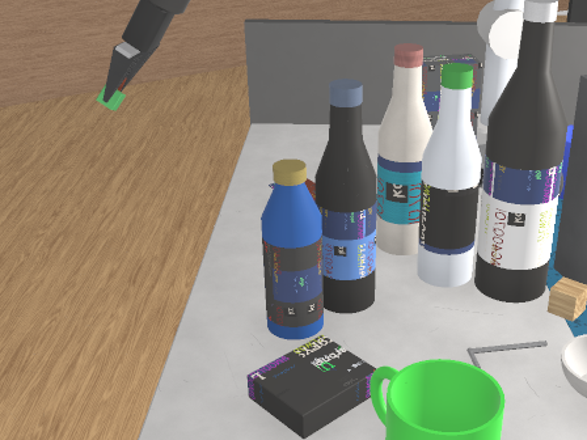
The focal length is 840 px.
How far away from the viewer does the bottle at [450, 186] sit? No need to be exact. 0.83 metres
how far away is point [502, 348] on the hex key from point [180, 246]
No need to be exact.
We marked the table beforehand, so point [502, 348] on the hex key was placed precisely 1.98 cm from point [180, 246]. About 1.98 metres, going by the photo. Is 1.98 cm a typo?
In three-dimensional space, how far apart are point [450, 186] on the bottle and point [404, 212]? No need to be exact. 0.1 metres
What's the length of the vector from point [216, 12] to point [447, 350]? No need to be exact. 3.6 metres
